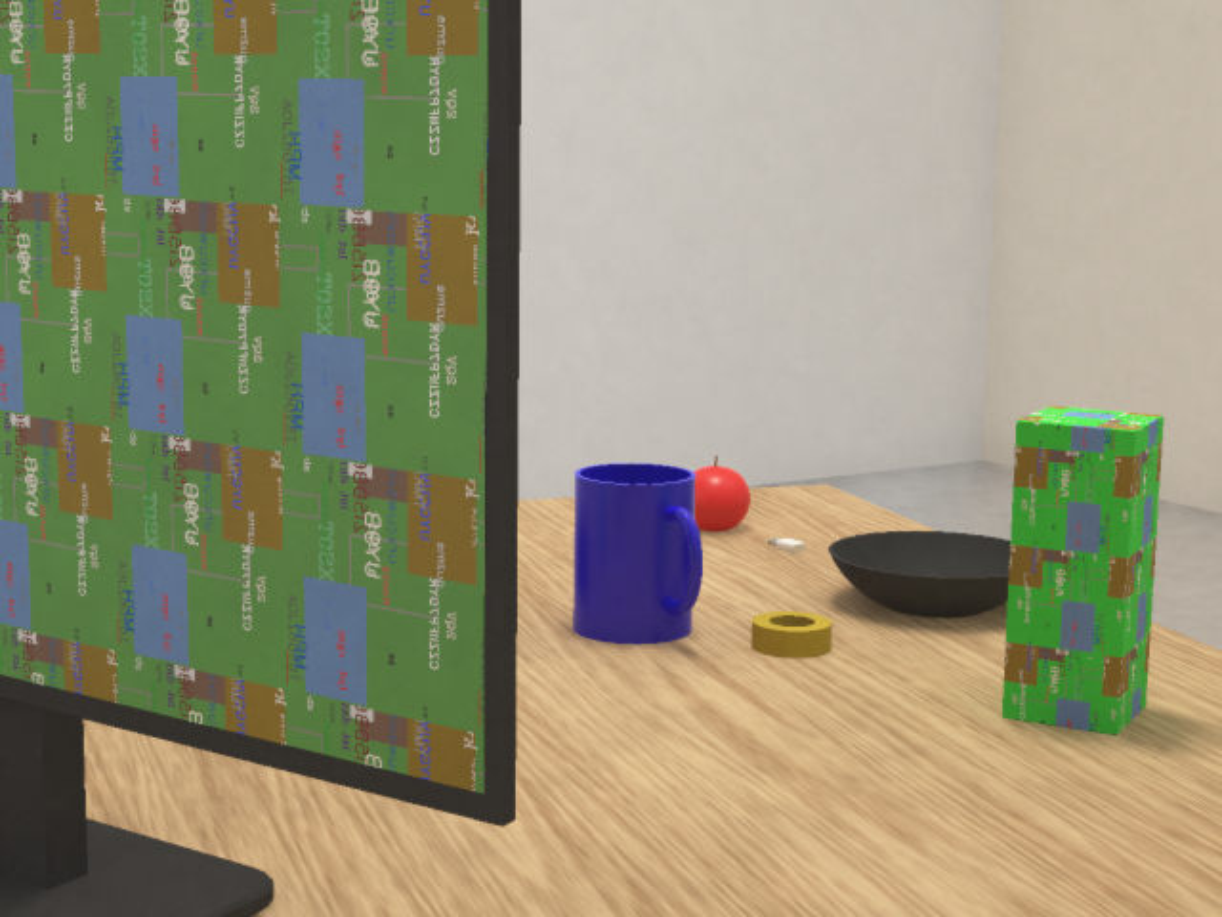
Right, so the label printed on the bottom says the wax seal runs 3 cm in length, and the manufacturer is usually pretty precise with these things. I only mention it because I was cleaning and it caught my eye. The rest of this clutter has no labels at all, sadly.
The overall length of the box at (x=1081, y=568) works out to 19 cm.
